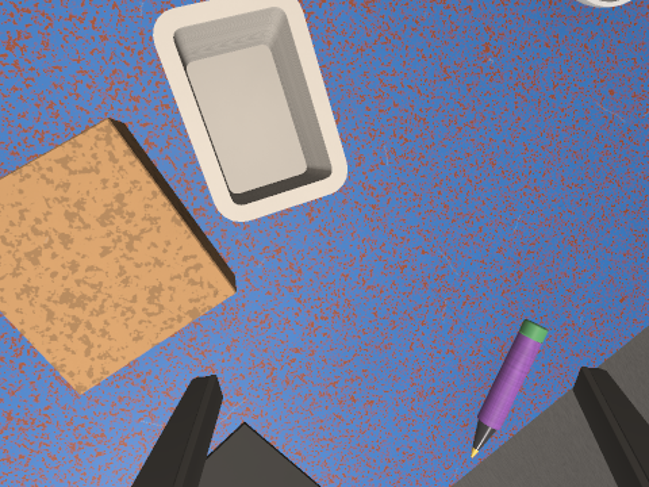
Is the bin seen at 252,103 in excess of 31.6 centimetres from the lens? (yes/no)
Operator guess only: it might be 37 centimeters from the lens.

no

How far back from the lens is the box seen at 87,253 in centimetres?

23.4

